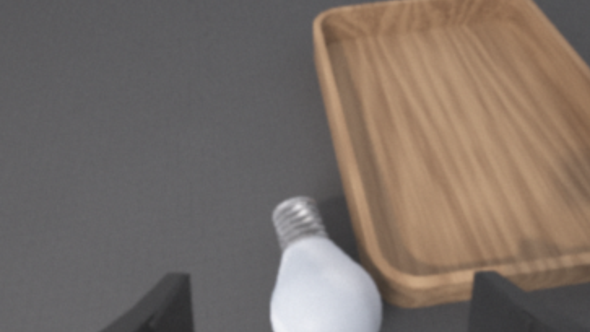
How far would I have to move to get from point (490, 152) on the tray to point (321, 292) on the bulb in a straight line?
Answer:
approximately 165 millimetres
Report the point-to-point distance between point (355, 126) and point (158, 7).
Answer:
approximately 249 millimetres
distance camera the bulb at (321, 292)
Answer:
approximately 151 millimetres
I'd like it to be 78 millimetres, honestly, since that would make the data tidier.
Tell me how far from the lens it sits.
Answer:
approximately 151 millimetres
